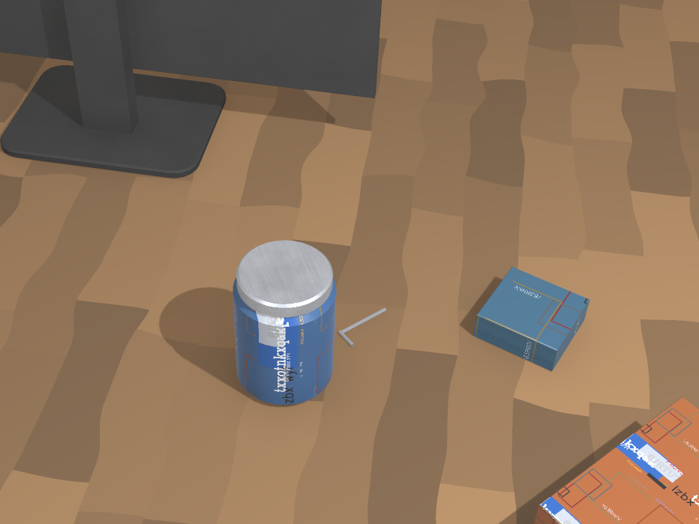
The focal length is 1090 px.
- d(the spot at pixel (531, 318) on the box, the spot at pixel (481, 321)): 0.045 m
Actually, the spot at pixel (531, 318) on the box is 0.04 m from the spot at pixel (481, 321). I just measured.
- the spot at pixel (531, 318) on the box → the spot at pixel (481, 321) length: 0.04 m
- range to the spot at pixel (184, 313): 0.912 m
